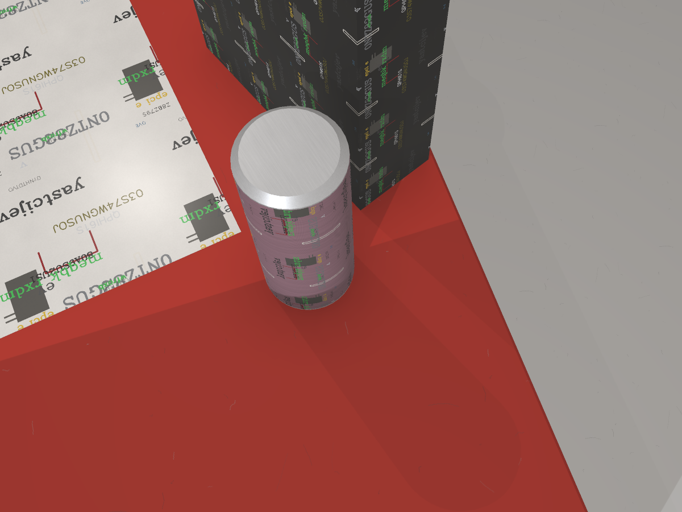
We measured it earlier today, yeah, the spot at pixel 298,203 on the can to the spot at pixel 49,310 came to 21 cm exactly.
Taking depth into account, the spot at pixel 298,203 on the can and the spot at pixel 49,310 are 21 cm apart.
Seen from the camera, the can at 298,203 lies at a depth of 35 cm.
